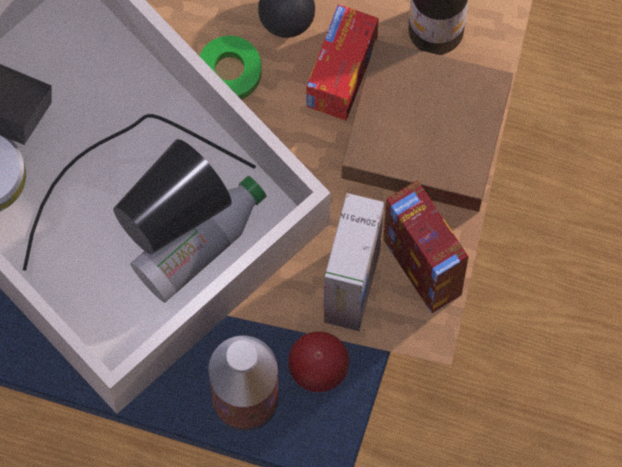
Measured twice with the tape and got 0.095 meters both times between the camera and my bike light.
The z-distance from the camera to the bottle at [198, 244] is 3.43 meters.
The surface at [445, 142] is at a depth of 3.46 meters.
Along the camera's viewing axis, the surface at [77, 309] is 3.46 meters out.
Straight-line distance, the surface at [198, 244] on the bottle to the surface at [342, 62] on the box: 0.24 meters.
